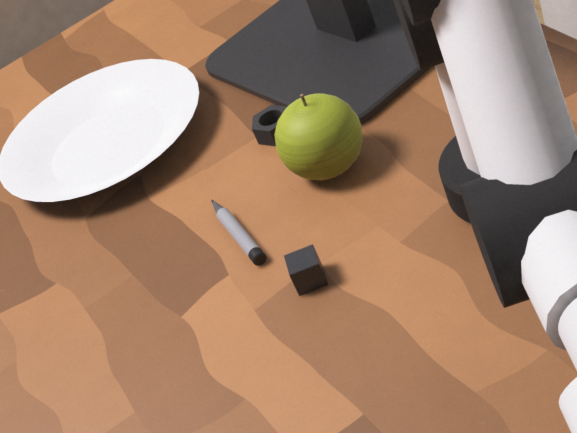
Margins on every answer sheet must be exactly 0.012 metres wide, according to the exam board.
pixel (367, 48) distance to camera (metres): 0.96
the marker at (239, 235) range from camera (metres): 0.83
